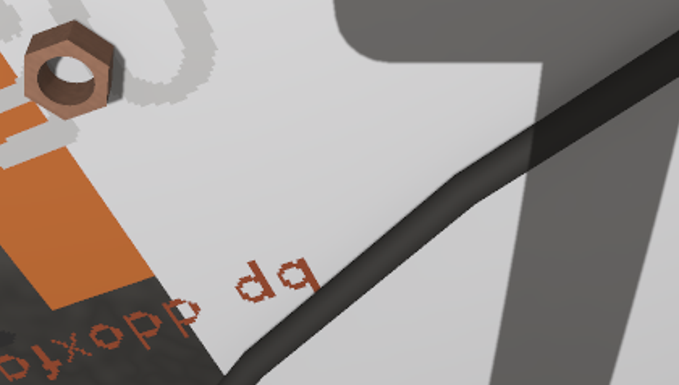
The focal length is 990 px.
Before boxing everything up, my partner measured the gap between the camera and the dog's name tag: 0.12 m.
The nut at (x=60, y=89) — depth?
Approx. 0.116 m

